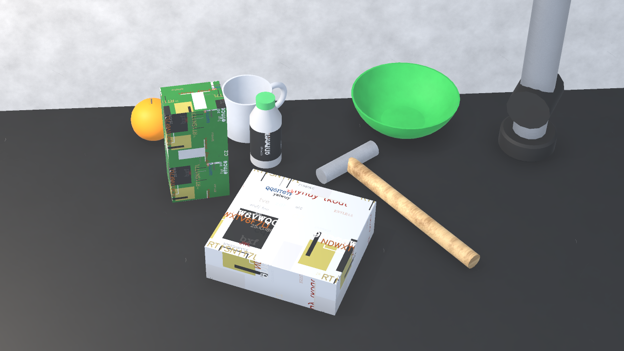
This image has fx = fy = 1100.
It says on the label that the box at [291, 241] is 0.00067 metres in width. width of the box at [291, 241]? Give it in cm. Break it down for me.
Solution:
0.00067 metres can't be right, so I'll go by the picture.
Distance from the camera ≈ 157.0 cm
Edge pixels: (222, 219), (360, 260)
Apparent size = sqrt((360 - 222)^2 + (260 - 219)^2) = 144 px
Actual size = distance from the camera * apparent size / focal length = 157.0 * 144 / 1100 = 20.6 cm
